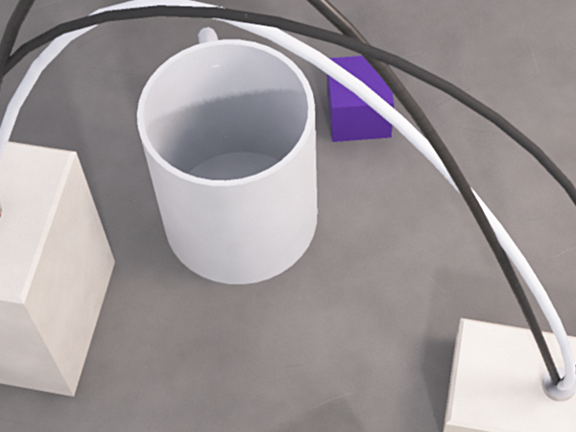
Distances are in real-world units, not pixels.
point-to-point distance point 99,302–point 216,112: 0.13 metres
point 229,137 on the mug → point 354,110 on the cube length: 0.08 metres
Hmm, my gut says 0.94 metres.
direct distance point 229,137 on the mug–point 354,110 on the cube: 0.08 metres
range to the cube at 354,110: 0.68 metres
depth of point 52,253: 0.56 metres
